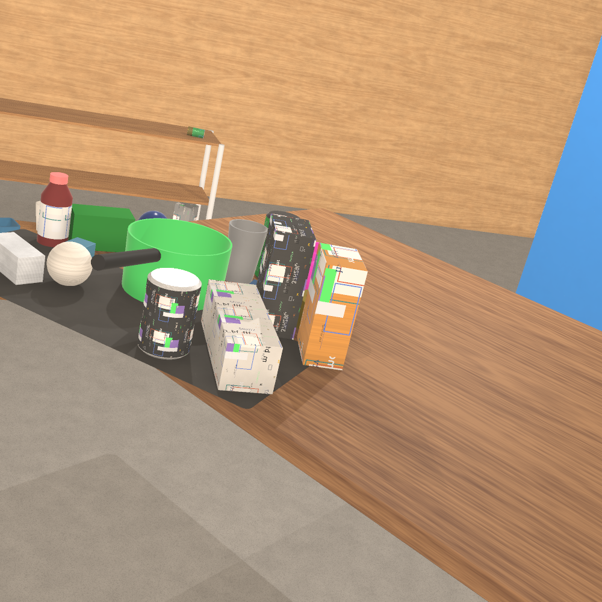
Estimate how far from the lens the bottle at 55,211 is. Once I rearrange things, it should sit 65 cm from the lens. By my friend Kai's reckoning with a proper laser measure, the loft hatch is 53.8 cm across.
139 cm
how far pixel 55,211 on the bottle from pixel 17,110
158.8 cm
